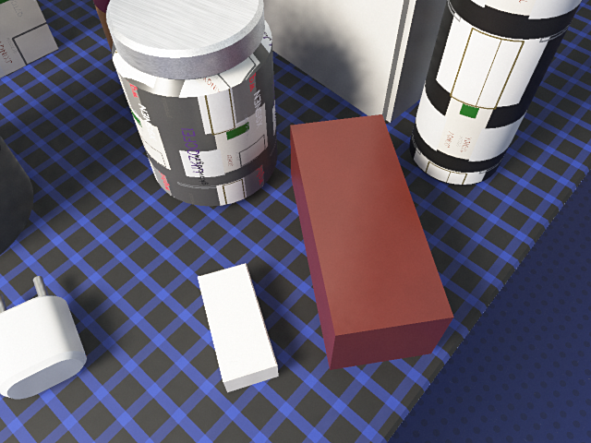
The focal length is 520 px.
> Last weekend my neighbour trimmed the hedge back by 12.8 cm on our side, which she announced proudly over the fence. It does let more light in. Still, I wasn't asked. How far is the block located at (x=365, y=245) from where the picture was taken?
22.7 cm.
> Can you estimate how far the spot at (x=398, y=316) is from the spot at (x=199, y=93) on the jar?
12.3 cm.
